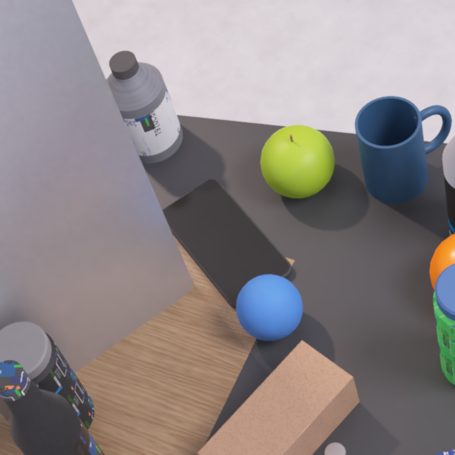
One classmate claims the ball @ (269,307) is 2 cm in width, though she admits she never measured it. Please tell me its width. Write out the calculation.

Distance from the camera ≈ 123.4 cm
Edges: (245, 284), (292, 330)
Span in the image = √((292 - 245)² + (330 - 284)²) = 66 px
Focal length ≈ 1250 px
True span = distance from the camera × span in the image / focal length = 123.4 × 66 / 1250 = 6.5 cm
